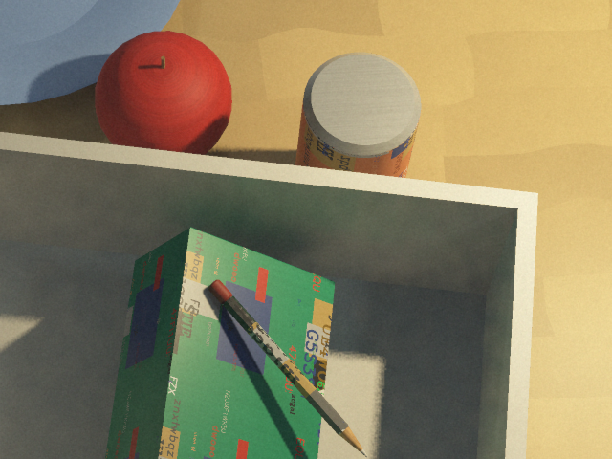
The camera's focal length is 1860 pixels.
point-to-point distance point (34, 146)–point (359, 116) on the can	7 inches
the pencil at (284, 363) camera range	39.1 inches
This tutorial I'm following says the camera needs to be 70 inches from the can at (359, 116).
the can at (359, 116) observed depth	40.5 inches
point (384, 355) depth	43.2 inches
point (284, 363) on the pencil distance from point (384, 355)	4.6 inches
